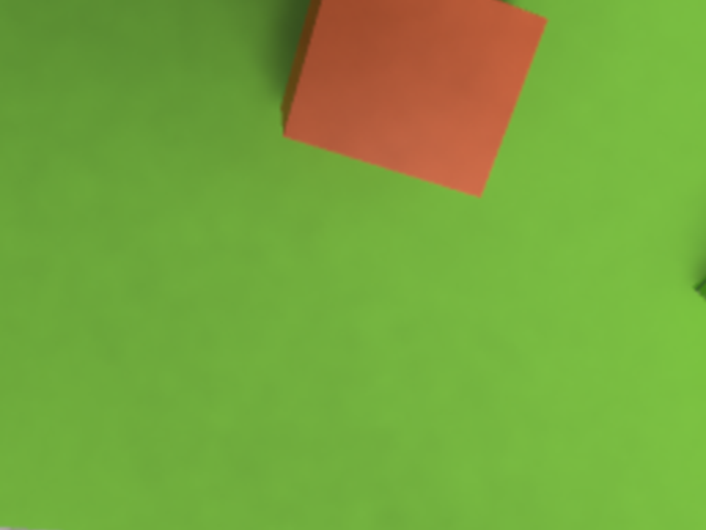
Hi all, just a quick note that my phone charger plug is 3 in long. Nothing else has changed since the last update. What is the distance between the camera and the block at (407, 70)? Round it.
The camera is 9 in from the block at (407, 70).
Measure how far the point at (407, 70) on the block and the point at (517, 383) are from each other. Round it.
Around 5 in.
